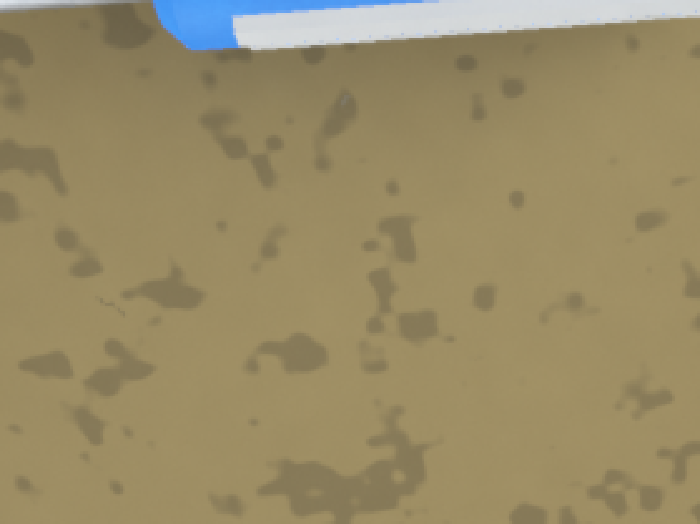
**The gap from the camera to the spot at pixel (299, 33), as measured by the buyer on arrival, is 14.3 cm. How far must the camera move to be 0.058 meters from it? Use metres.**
0.085

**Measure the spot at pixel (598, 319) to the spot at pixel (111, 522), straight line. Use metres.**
0.096

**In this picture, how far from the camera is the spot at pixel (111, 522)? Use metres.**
0.213

